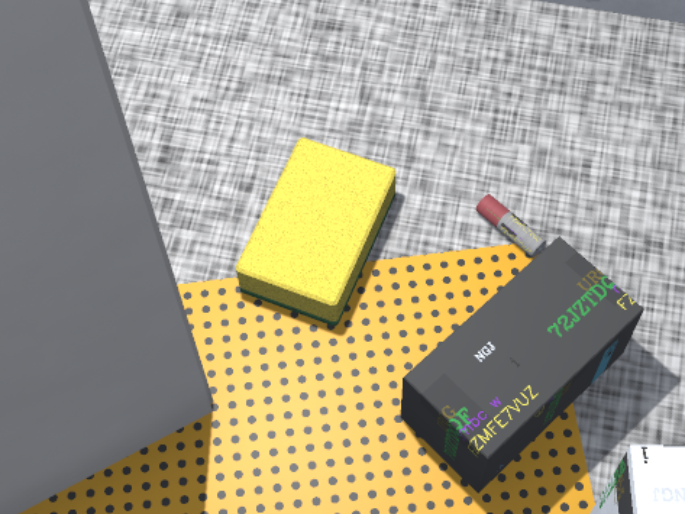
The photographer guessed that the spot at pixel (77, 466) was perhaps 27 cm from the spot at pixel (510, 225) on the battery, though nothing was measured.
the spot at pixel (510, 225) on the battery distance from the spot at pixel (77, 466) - 31.2 cm.
